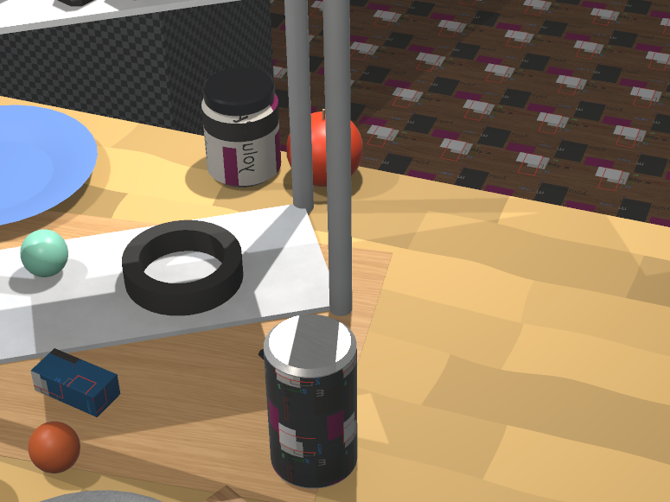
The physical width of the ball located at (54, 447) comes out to 3.9 cm.
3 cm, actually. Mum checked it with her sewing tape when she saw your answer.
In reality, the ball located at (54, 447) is 3 cm wide.
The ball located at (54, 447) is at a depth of 78.3 cm.
